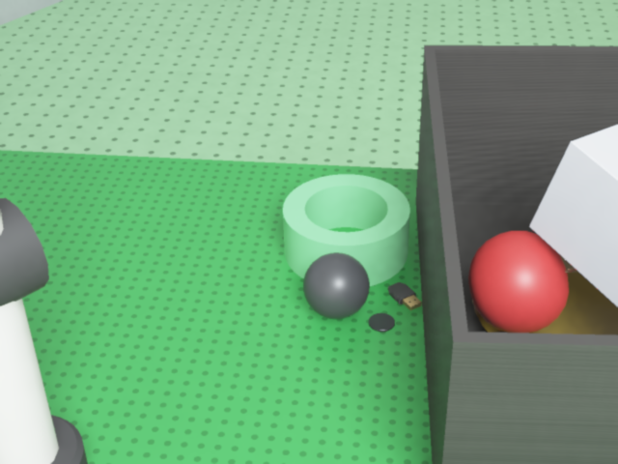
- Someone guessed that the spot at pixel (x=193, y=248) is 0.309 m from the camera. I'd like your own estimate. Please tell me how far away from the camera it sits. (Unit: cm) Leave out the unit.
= 91.6
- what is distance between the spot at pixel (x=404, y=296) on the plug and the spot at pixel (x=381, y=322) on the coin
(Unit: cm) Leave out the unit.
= 3.5
